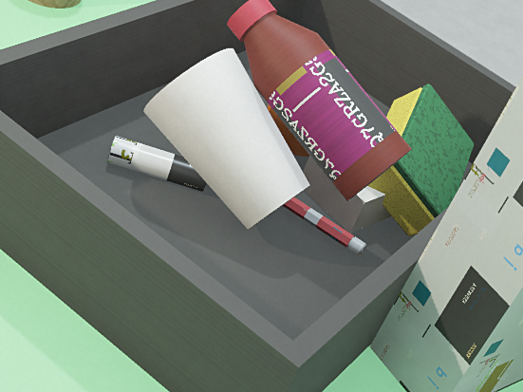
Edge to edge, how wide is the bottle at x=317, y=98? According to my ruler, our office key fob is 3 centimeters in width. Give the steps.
Depth ≈ 60.3 cm
Edges: (279, 116), (342, 65)
Apparent span = sqrt((342 - 279)^2 + (116 - 65)^2) = 81 px
Focal length ≈ 970 px
Physical span = depth * apparent span / focal length = 60.3 * 81 / 970 = 5.0 cm
